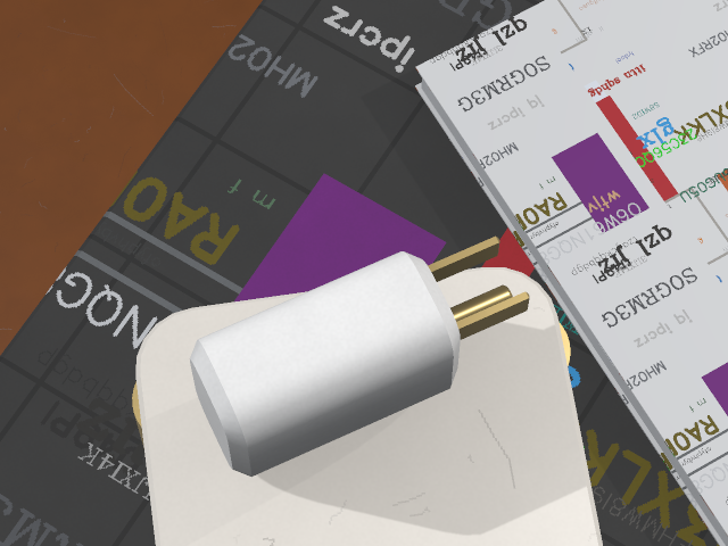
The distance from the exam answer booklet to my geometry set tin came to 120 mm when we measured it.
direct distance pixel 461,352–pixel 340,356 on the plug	41 mm
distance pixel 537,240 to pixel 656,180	47 mm
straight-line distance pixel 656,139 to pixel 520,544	370 mm
